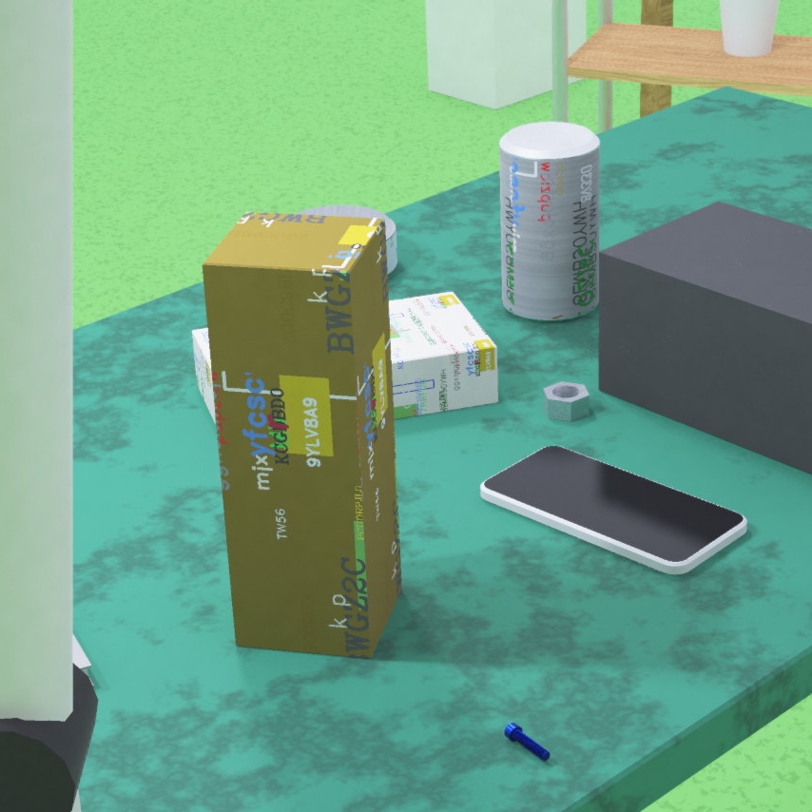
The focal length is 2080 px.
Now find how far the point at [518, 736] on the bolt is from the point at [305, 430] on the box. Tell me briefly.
Roughly 6.9 inches.
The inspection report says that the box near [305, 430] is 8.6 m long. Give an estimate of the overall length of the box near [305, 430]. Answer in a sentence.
It looks closer to 8.6 inches, so I'd double-check that 8.6 m.
